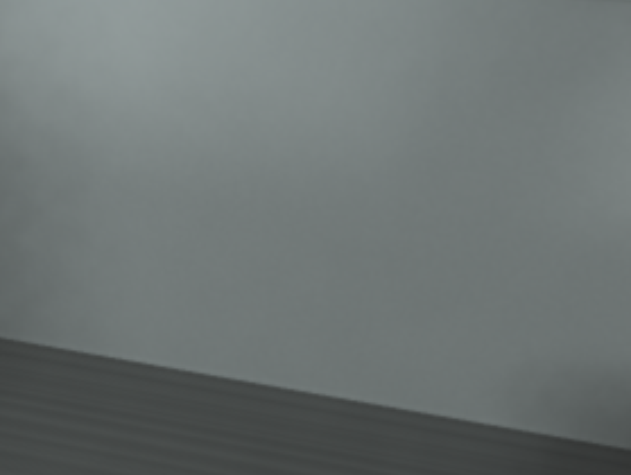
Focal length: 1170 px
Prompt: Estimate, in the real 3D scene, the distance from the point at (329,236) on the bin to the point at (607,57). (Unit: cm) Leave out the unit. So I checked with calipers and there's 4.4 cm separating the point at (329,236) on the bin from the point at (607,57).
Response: 4.4

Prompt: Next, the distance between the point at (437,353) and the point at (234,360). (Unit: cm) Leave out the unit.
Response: 3

